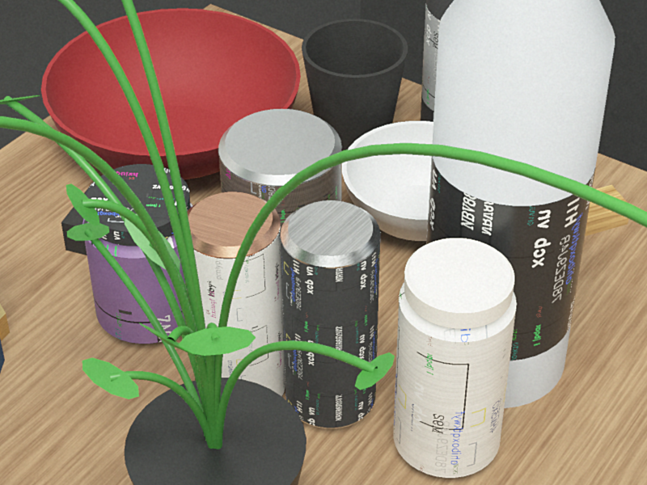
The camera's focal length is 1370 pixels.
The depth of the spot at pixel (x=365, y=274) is 72 centimeters.
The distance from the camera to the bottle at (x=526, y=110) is 66 centimeters.
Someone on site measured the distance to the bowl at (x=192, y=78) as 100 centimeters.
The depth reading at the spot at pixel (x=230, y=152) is 78 centimeters.
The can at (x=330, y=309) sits 70 centimeters from the camera.
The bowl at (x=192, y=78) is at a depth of 100 centimeters.
